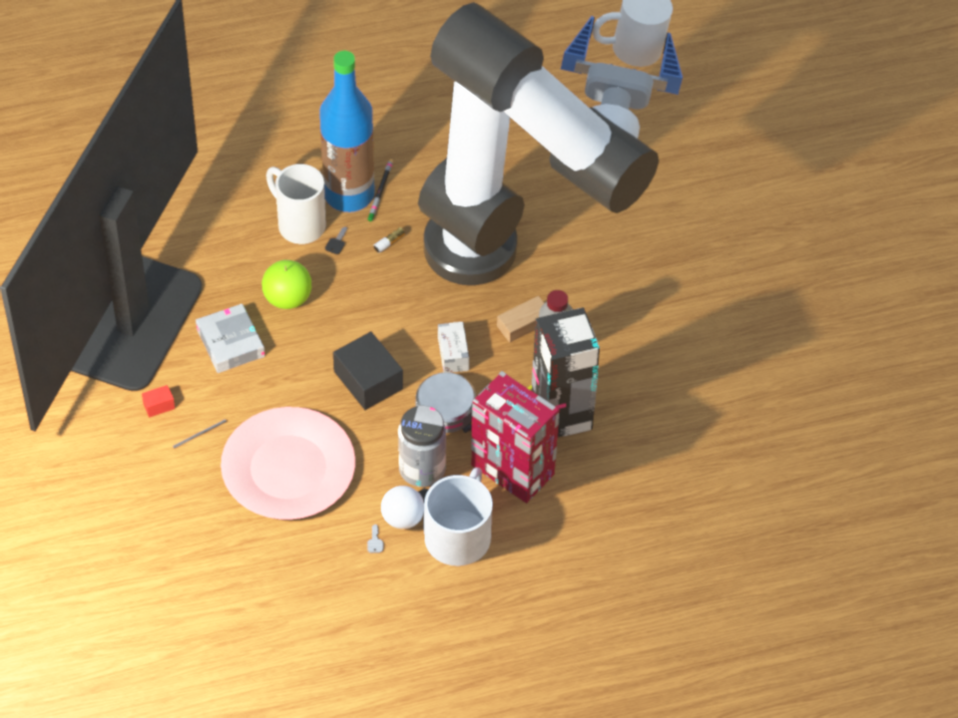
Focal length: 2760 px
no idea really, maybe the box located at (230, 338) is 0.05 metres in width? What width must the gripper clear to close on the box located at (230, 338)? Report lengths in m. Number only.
0.07
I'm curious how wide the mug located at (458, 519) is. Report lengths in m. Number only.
0.09
